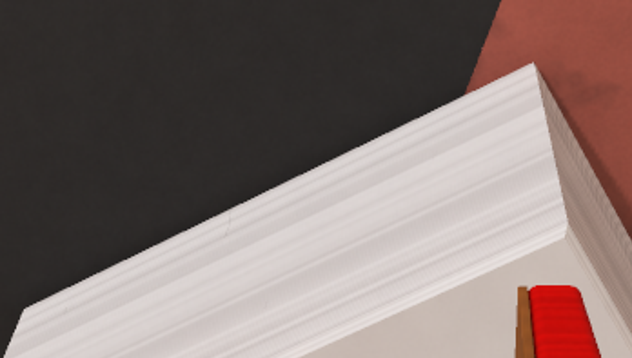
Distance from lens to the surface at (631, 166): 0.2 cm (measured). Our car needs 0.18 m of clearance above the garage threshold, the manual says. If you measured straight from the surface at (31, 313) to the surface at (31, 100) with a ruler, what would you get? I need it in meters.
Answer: 0.037 m
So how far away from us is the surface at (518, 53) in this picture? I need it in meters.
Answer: 0.192 m
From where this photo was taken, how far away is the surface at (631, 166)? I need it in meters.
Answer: That 0.2 cm doesn't fit this picture. I'd estimate 0.2 m.
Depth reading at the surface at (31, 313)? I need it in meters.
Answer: 0.215 m
